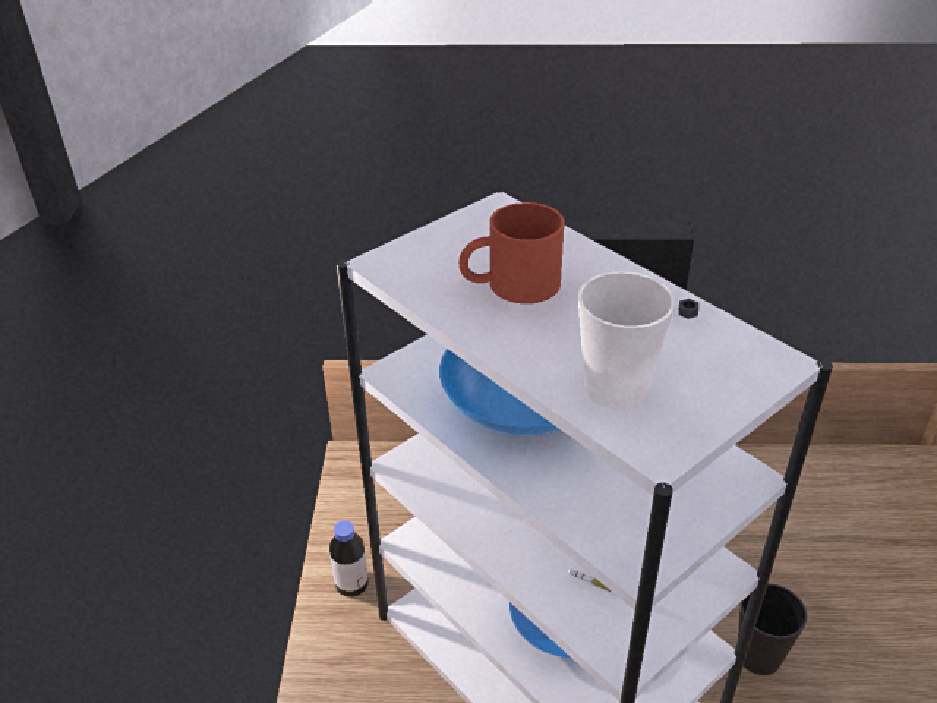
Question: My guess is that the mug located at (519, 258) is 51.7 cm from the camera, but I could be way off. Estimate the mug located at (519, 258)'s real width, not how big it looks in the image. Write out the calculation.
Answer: Distance ≈ 94.8 cm
Edge pixels: (463, 249), (561, 255)
Apparent span = √((561 − 463)² + (255 − 249)²) = 98 px
Focal length ≈ 940 px
Actual span = distance × apparent span ÷ focal length = 94.8 × 98 ÷ 940 = 9.9 cm
